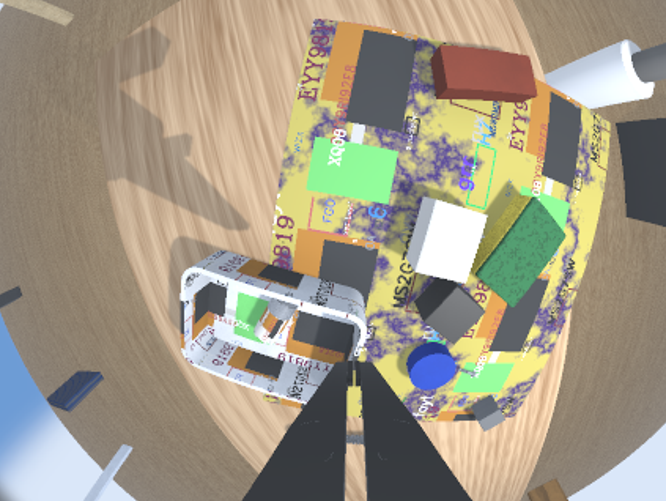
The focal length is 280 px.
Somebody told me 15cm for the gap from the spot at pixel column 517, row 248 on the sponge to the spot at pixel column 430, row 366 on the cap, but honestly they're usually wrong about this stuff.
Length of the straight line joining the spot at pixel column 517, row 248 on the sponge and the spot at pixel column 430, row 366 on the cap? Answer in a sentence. I get 14.8cm.
